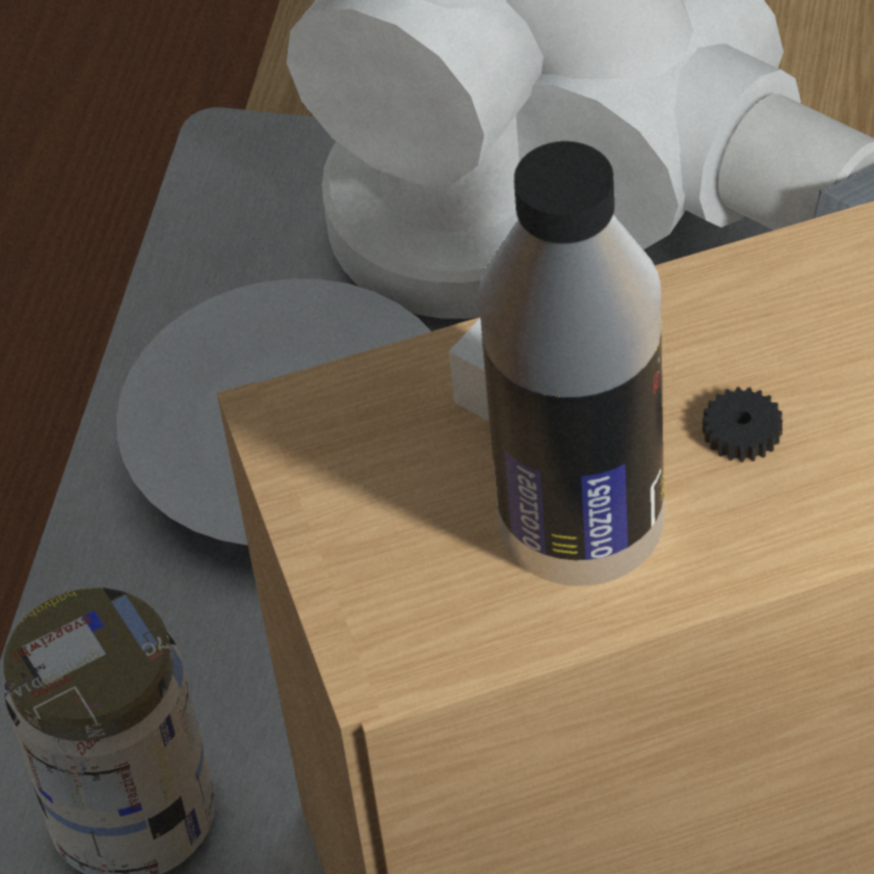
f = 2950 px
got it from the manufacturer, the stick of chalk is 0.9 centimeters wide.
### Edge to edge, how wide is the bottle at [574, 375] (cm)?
Approx. 5.6 centimeters.

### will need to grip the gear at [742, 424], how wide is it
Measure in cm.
Approx. 2.8 centimeters.

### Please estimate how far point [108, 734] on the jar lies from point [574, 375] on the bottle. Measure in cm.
Approx. 35 centimeters.

